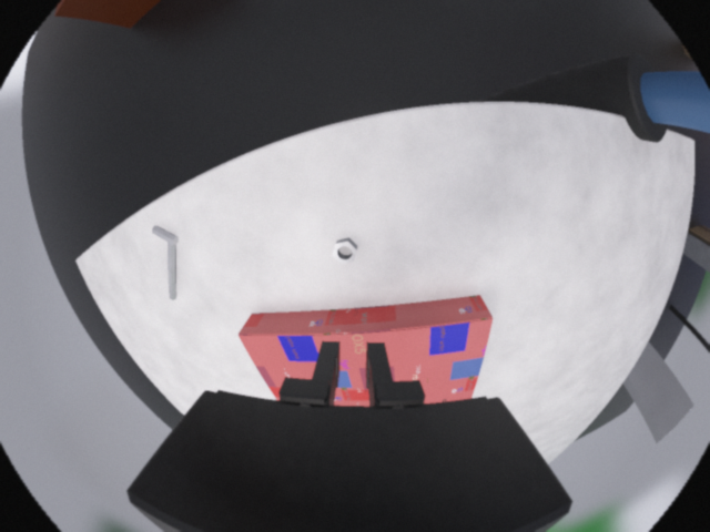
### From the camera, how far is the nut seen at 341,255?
That's 0.182m.

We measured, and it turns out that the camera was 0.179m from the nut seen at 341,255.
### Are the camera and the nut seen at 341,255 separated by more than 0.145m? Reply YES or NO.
YES.

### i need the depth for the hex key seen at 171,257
It's 0.19m away.

